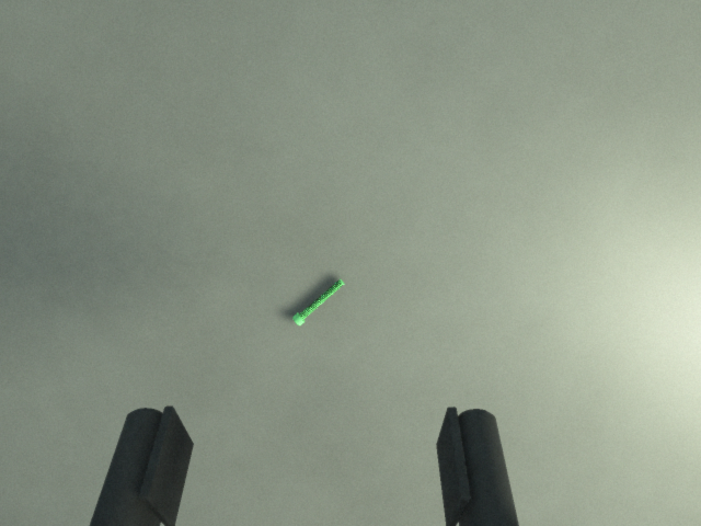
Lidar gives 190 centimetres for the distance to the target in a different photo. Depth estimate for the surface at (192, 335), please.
Approximately 19.8 centimetres

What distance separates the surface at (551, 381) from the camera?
Approximately 21.7 centimetres

